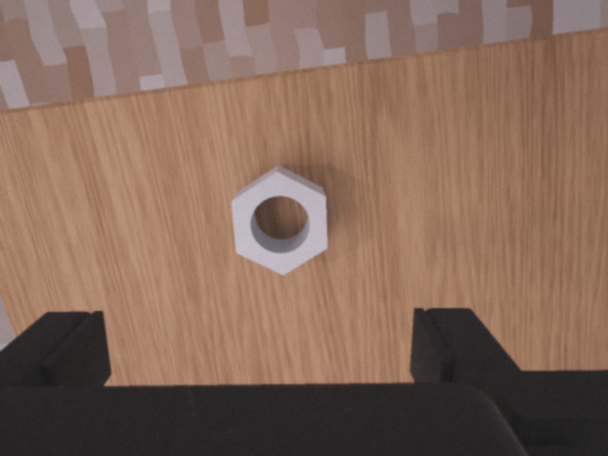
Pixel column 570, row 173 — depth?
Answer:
206 mm
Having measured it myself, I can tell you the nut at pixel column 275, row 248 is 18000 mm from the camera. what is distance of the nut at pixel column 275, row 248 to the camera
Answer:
Roughly 197 mm. The 18000 mm figure must have the wrong number or unit.
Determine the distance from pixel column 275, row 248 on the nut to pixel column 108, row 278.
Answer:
83 mm
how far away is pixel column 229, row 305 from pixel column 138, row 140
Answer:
87 mm
